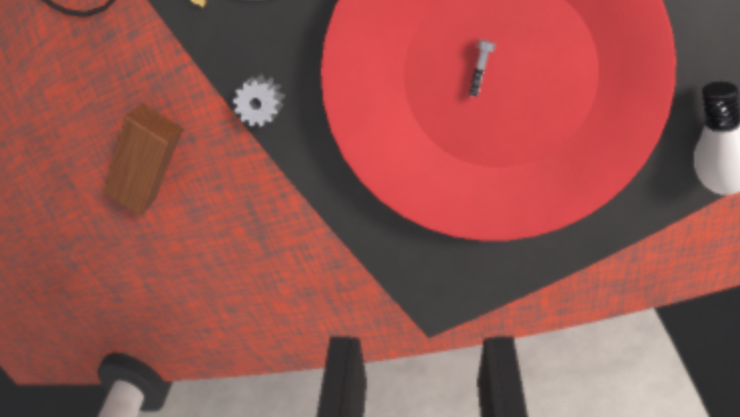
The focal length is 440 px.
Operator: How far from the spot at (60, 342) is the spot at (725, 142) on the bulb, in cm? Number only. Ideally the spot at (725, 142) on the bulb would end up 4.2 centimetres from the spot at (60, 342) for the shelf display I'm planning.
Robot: 67.8
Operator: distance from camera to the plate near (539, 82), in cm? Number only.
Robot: 24.3
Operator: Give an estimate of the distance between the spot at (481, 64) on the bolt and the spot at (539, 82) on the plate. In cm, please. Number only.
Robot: 4
